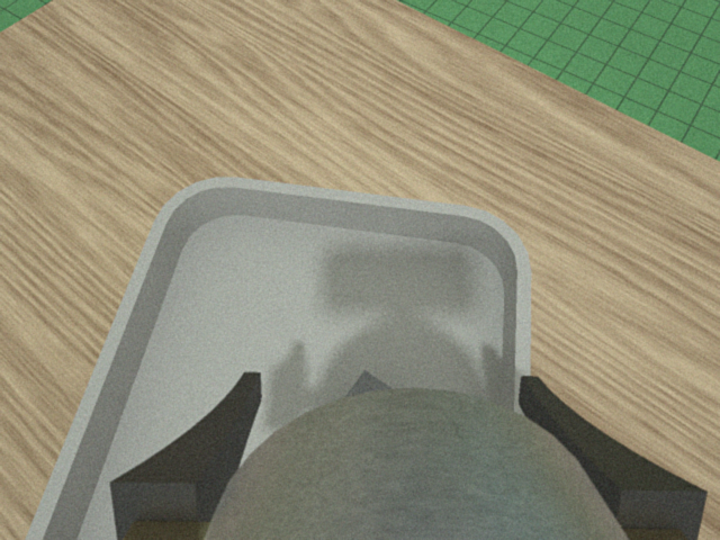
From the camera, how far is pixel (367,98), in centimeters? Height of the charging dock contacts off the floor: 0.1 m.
33.4 cm
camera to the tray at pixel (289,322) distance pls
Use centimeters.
26 cm
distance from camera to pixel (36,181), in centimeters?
30.6 cm
